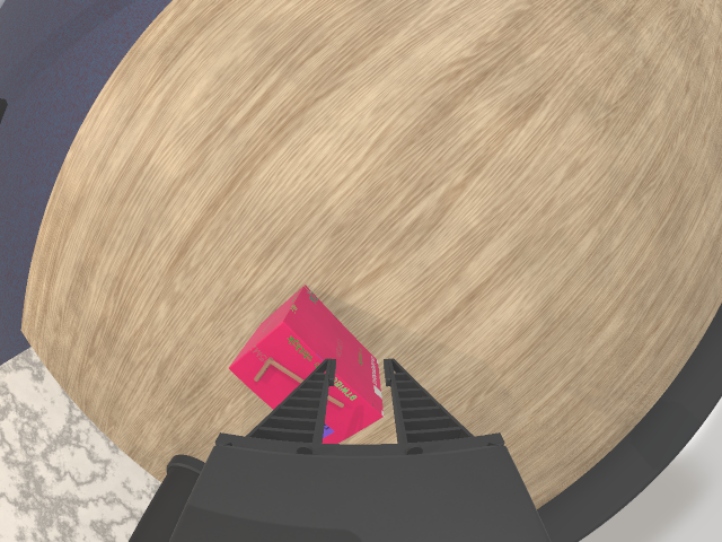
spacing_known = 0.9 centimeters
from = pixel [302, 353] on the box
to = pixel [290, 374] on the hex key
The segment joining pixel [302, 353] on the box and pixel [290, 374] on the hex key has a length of 0.9 centimeters.
